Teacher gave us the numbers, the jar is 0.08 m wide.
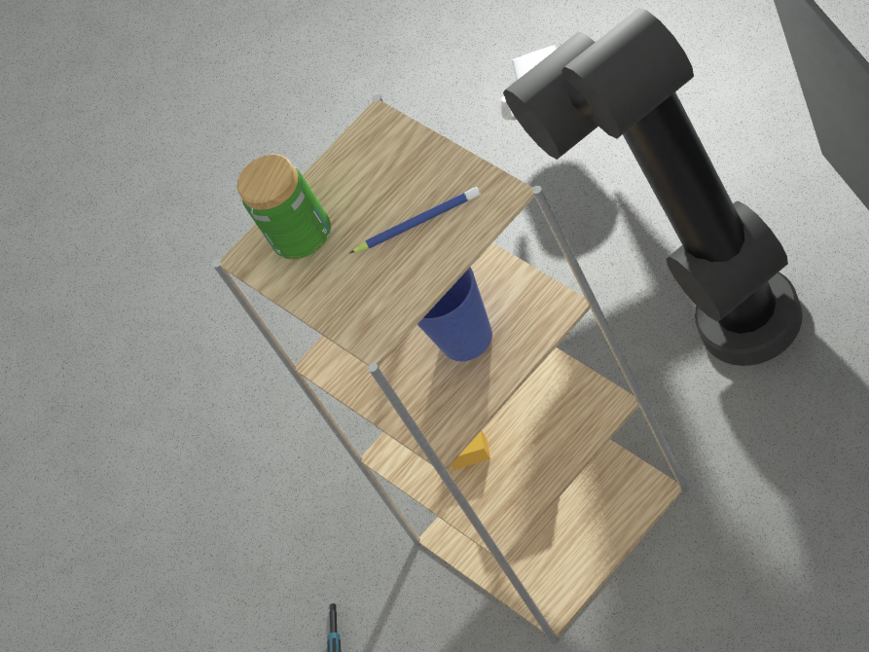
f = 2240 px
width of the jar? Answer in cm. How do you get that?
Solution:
Actual span ≈ 8.0 cm (from the question)
So the width is 8.0 cm.
